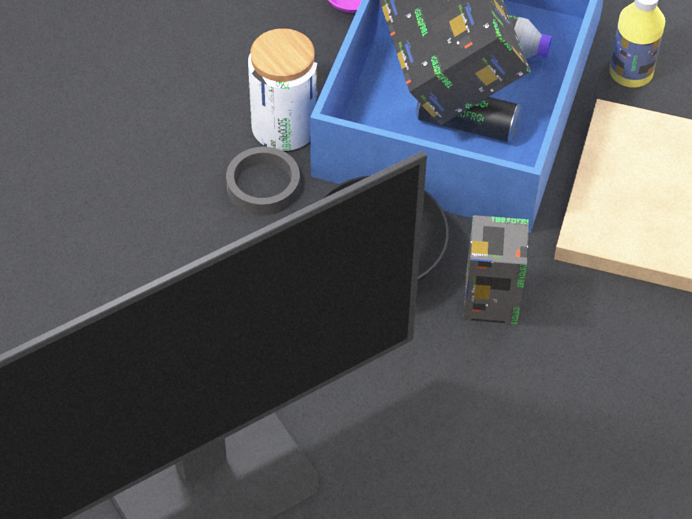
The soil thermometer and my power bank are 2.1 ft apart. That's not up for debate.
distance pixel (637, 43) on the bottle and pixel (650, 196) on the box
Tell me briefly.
They're about 0.7 ft apart.
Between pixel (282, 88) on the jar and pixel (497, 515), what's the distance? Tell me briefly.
That's roughly 2 ft.
